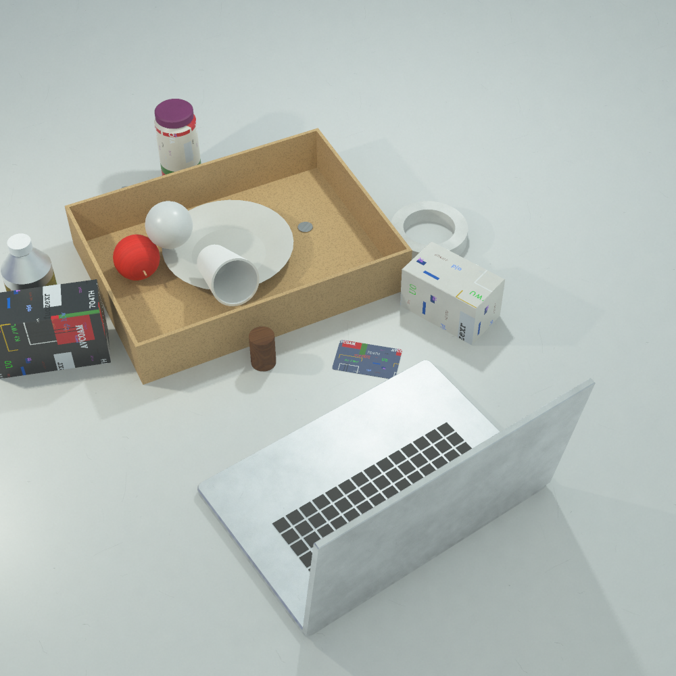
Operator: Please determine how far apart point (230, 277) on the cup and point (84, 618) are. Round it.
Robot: 0.5 m
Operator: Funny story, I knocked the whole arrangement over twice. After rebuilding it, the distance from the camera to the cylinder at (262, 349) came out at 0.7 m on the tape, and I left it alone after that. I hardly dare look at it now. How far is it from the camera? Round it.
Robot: 0.7 m
